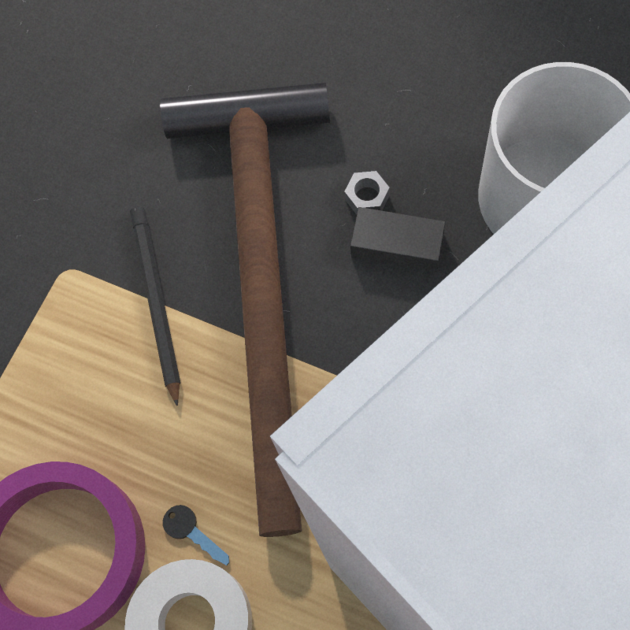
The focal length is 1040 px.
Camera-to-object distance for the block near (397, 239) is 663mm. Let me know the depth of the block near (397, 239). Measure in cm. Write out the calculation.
Depth ~ 66.3 cm (given)
Answer: 66.3 cm
